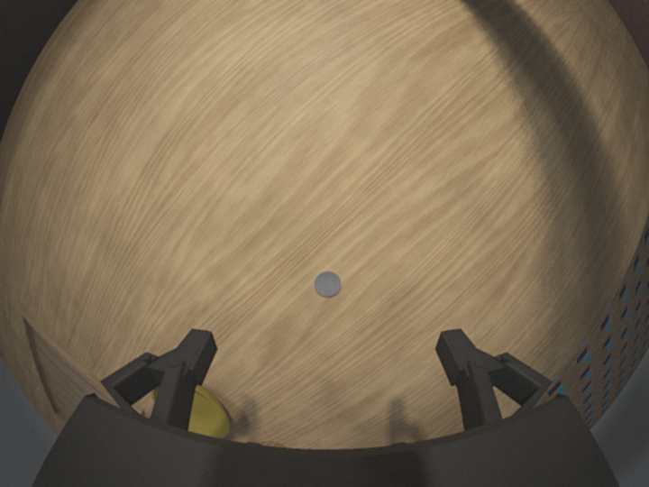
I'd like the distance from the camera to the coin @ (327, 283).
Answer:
~192 millimetres
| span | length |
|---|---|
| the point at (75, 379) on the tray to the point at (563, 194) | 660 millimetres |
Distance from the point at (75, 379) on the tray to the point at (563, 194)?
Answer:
660 millimetres
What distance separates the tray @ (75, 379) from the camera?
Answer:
~207 millimetres
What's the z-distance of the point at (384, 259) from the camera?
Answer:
~176 millimetres
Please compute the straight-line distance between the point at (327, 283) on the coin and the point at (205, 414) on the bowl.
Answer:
~196 millimetres
